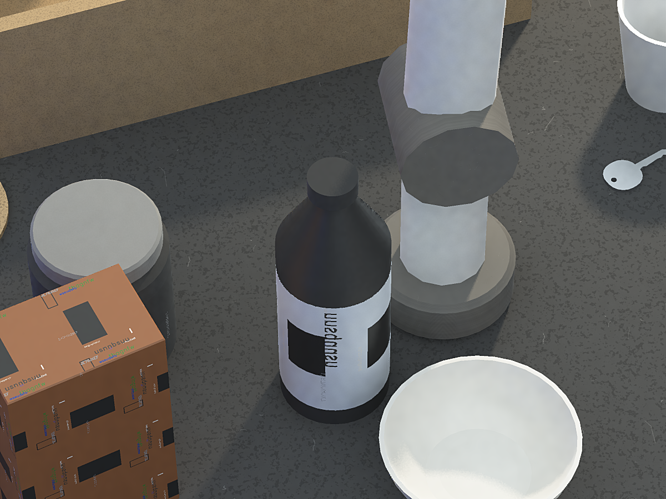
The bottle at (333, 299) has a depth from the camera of 1.64 m.
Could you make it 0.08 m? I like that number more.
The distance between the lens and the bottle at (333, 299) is 1.64 m.
